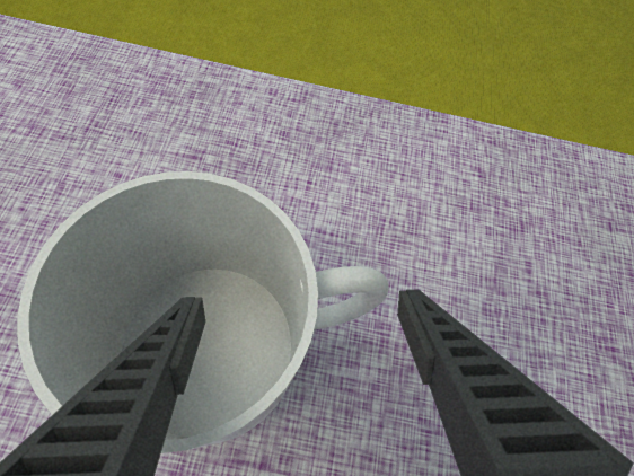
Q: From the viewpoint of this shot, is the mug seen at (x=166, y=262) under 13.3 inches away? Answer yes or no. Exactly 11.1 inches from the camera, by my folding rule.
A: Yes
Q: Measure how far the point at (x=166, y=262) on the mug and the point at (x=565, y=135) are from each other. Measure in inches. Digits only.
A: 73.1
